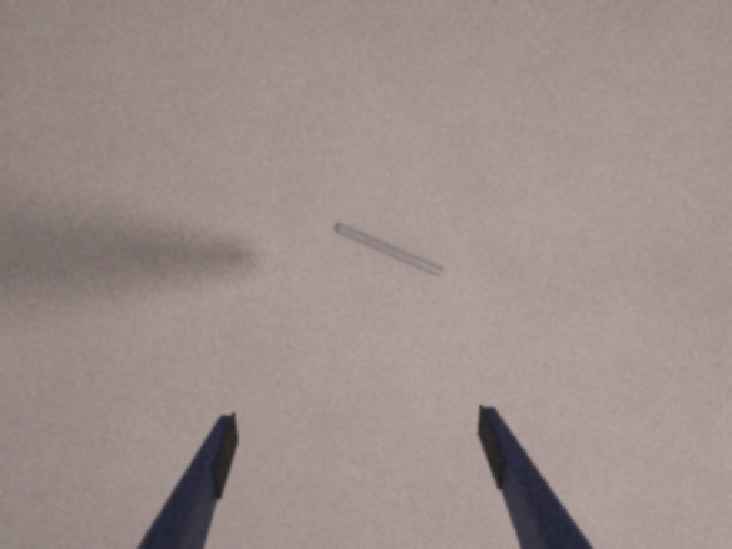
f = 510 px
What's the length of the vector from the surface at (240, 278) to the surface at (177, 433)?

9.5 cm

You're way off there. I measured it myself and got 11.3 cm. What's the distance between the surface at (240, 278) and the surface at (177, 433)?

11.3 cm

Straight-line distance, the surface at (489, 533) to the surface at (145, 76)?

37.4 cm

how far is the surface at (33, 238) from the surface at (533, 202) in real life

33.2 cm

